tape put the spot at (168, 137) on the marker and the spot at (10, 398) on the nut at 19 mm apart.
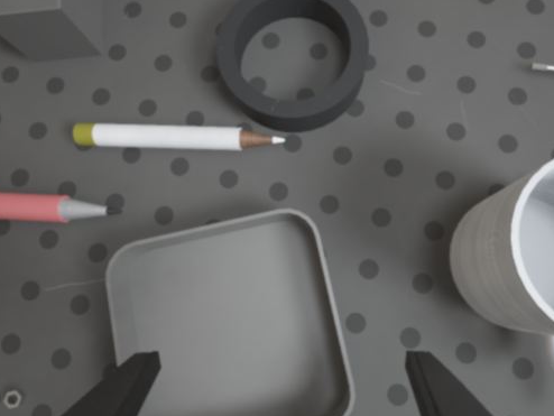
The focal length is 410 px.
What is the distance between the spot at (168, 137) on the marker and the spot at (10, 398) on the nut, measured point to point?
About 19.2 centimetres, going by the photo. Is 19 mm a typo?
